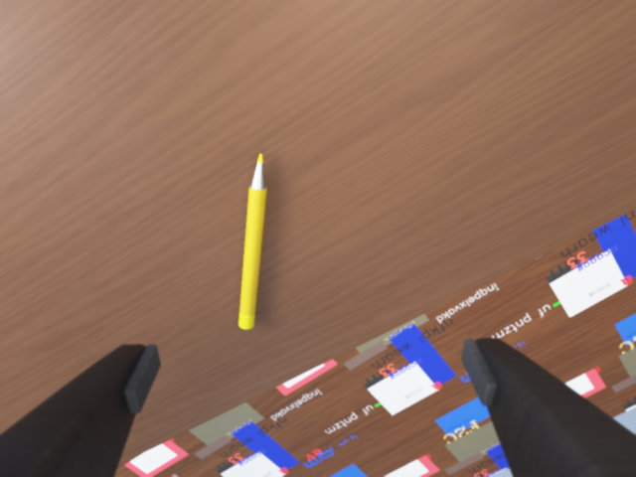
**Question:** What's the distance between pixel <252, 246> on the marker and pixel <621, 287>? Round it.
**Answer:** 0.27 m

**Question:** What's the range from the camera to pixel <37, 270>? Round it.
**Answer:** 0.29 m

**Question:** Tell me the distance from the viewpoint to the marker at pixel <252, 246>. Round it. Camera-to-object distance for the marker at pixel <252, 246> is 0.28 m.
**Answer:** 0.28 m

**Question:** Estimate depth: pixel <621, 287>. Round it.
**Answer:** 0.32 m

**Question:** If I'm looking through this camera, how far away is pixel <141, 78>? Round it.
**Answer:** 0.24 m

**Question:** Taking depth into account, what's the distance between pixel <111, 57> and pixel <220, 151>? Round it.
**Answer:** 0.08 m

